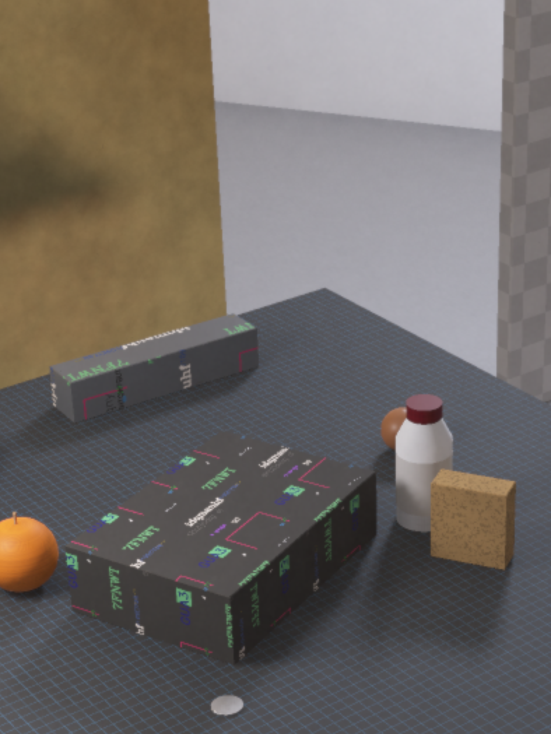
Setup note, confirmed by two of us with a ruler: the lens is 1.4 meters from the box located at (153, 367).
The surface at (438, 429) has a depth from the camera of 1.19 meters.
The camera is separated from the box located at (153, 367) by 1.4 meters.
